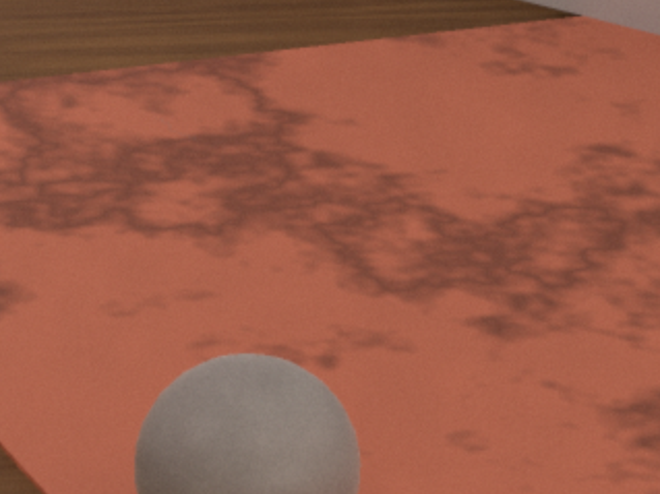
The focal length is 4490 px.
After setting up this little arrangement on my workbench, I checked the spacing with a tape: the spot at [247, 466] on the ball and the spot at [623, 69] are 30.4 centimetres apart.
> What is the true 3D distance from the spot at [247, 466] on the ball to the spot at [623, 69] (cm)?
30.4 centimetres
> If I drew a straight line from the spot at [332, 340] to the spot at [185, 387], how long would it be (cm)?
11.7 centimetres
